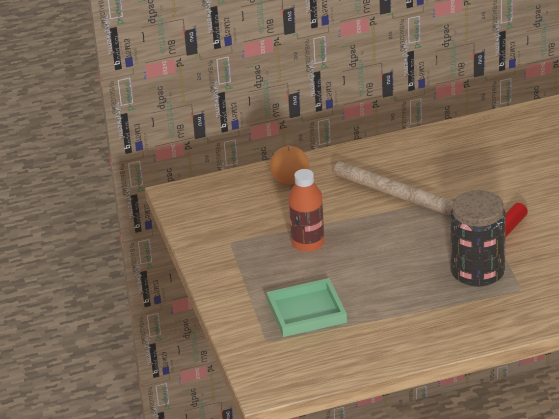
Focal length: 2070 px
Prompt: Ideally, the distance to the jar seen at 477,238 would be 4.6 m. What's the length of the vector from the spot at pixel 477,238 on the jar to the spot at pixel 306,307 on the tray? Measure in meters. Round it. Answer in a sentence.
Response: Taking depth into account, the spot at pixel 477,238 on the jar and the spot at pixel 306,307 on the tray are 0.3 m apart.

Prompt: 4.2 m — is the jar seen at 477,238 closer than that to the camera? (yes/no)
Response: Yes

